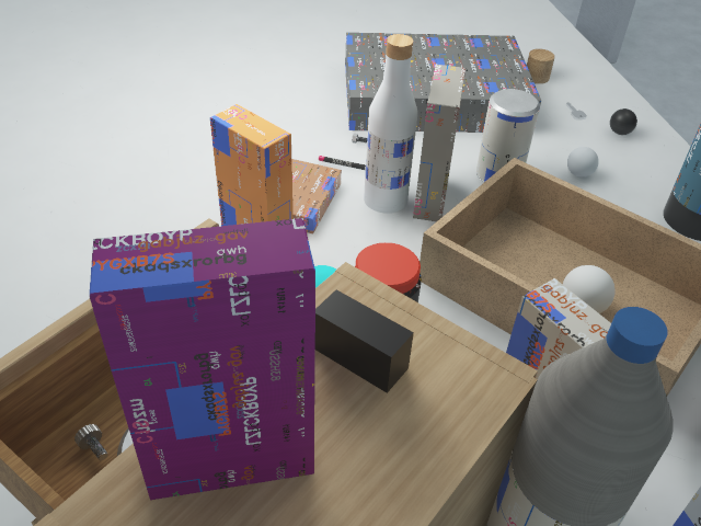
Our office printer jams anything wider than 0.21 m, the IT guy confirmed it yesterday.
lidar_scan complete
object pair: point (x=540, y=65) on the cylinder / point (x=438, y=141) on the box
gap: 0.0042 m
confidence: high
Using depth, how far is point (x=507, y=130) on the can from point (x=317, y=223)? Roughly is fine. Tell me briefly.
About 0.28 m apart.

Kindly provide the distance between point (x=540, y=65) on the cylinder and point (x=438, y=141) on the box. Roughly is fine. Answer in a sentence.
It looks closer to 0.43 m, so I'd double-check that 0.0042 m.

